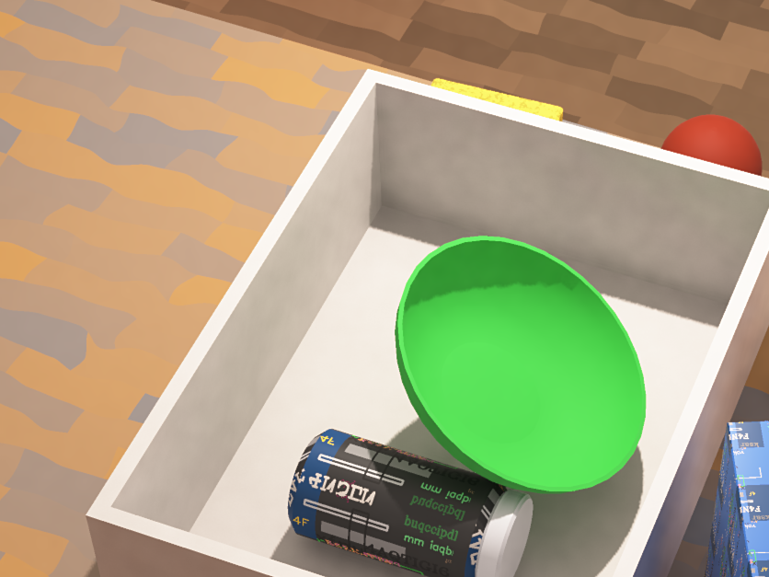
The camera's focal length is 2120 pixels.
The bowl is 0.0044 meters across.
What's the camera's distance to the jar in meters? around 1.26 meters
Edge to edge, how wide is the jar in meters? around 0.07 meters
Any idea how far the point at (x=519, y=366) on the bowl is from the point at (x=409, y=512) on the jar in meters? around 0.14 meters
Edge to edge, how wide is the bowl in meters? About 0.18 meters, going by the photo. Is 0.0044 meters a typo?
